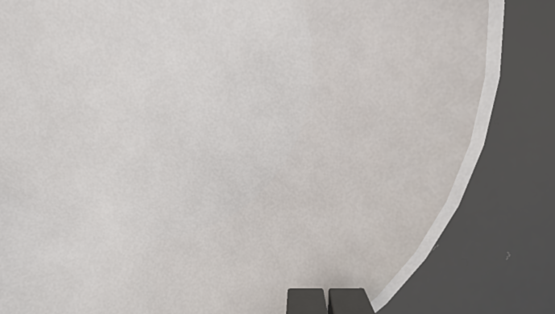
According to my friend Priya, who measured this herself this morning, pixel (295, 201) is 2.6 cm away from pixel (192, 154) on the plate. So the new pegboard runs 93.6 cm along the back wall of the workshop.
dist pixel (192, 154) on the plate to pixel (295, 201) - 2.6 cm.
